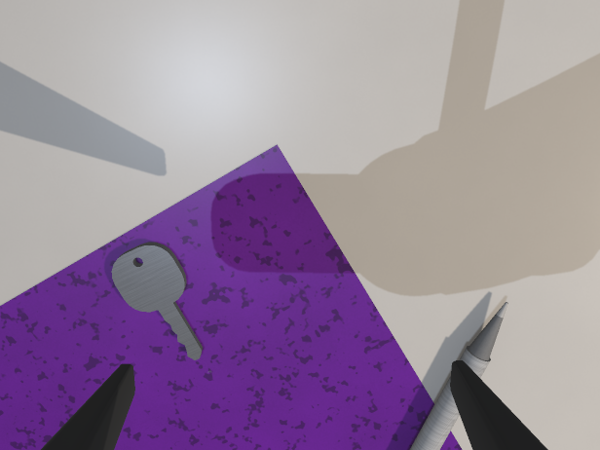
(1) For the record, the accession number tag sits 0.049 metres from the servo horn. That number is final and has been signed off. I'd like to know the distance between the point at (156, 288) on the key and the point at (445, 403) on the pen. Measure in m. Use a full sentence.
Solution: Taking depth into account, the point at (156, 288) on the key and the point at (445, 403) on the pen are 0.129 metres apart.
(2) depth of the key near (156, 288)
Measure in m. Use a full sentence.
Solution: The depth of the key near (156, 288) is 0.259 metres.
